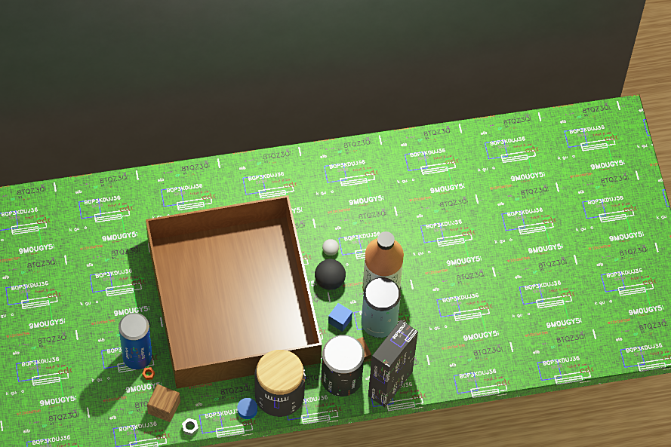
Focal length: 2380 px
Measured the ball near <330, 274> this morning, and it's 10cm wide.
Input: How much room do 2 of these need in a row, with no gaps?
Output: 20cm
